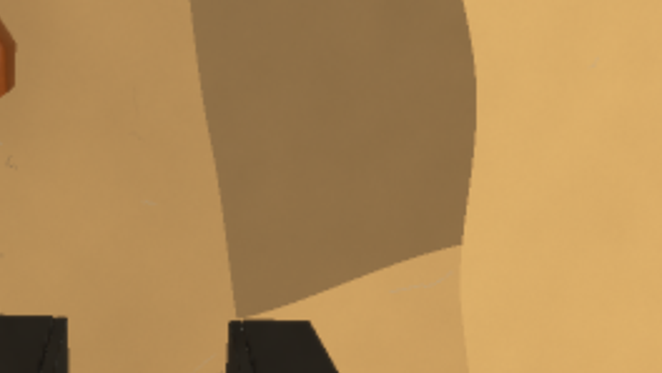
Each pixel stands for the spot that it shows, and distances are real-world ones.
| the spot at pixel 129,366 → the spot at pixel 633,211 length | 101 millimeters |
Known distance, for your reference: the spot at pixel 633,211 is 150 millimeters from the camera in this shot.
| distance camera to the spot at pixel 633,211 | 150 millimeters |
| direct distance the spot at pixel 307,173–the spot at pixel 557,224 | 48 millimeters |
